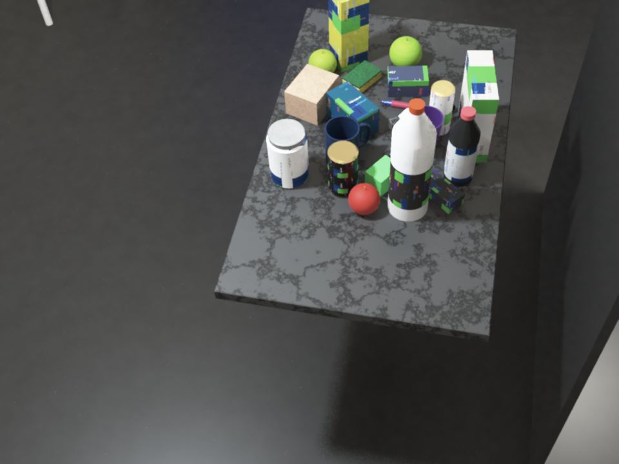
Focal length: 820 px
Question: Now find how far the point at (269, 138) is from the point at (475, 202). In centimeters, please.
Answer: Roughly 48 centimetres

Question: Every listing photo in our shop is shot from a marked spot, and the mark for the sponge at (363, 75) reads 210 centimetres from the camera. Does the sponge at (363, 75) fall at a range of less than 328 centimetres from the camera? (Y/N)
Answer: Y

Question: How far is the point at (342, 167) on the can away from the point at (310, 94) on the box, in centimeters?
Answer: Roughly 28 centimetres

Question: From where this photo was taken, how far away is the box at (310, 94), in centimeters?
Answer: Roughly 200 centimetres

